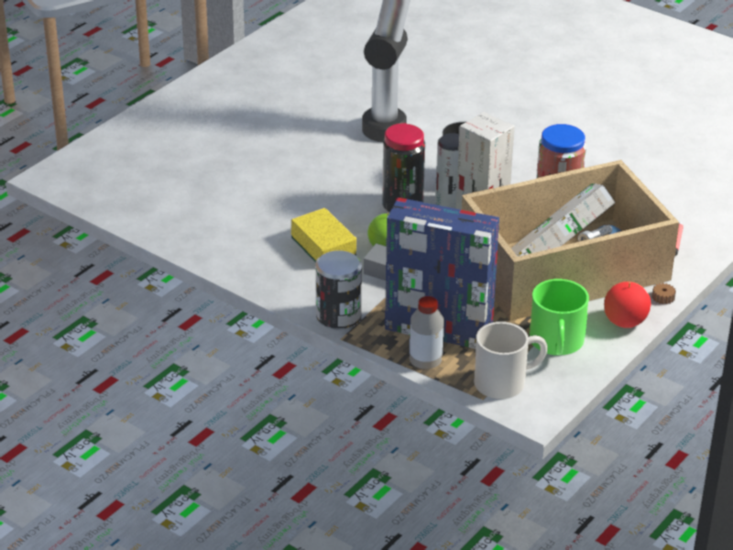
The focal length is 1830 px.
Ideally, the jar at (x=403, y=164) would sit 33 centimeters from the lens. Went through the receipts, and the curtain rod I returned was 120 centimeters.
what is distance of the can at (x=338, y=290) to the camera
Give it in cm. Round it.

It's 291 centimeters away.

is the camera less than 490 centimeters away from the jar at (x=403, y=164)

yes

